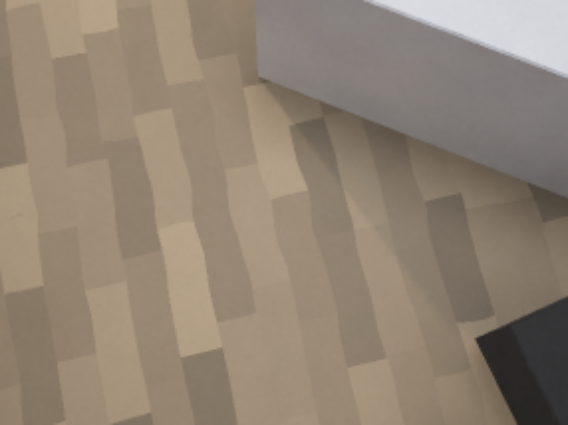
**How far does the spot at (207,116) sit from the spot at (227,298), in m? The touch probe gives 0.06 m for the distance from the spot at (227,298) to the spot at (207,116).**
I get 0.06 m.

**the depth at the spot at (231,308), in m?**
The depth is 0.22 m.

